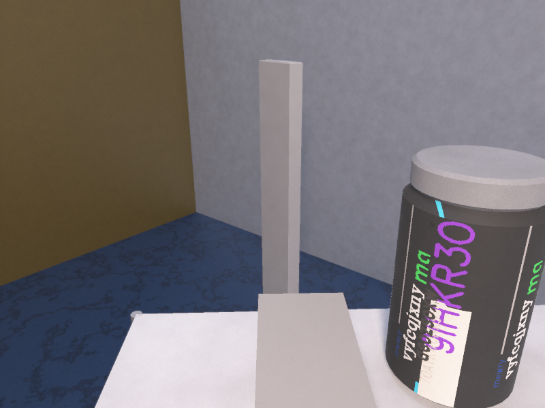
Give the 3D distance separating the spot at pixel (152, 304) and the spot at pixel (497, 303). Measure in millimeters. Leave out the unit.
2760
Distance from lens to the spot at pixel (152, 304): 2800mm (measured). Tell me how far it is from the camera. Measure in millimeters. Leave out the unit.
2800
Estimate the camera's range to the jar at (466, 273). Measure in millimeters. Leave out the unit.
200
